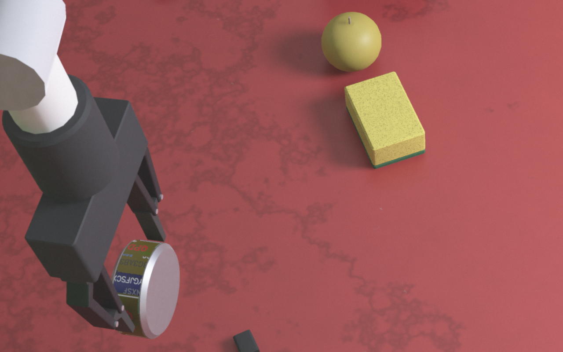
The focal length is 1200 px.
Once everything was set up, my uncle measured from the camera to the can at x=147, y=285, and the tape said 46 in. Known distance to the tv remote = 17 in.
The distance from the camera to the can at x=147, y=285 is 46 in.
